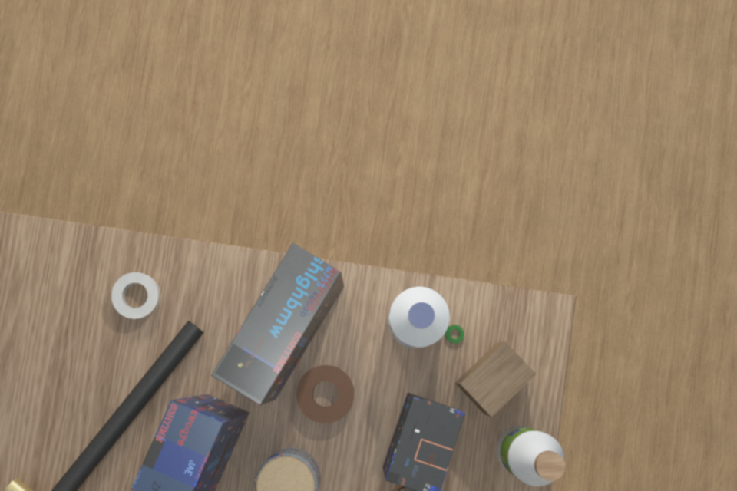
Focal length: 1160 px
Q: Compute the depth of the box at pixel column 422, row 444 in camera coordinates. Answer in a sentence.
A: In camera coordinates, the box at pixel column 422, row 444 has a depth of 126 centimeters.
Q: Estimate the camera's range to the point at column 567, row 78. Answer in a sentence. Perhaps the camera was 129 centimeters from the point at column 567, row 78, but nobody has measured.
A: The distance from the camera to the point at column 567, row 78 is 221 centimeters.
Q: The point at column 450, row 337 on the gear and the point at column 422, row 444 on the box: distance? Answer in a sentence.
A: The segment joining the point at column 450, row 337 on the gear and the point at column 422, row 444 on the box has a length of 21 centimeters.
